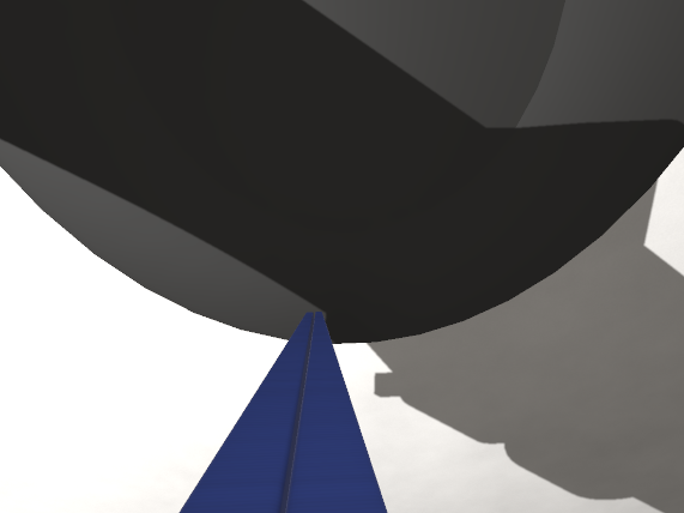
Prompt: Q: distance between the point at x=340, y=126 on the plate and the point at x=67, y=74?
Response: roughly 0.075 metres

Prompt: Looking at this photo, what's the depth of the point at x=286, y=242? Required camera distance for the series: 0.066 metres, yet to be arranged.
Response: roughly 0.101 metres

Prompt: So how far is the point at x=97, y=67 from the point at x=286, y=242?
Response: roughly 0.07 metres

